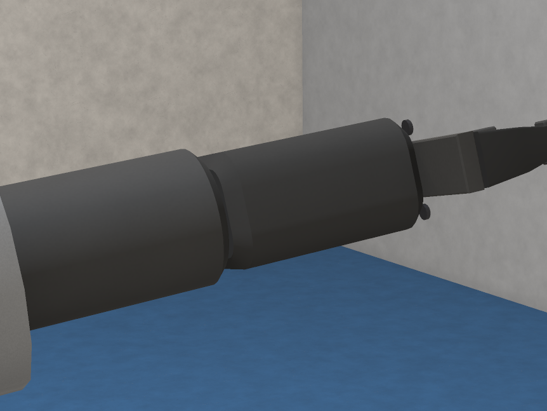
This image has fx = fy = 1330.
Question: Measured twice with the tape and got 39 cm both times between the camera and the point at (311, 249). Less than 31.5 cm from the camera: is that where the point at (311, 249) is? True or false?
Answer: False

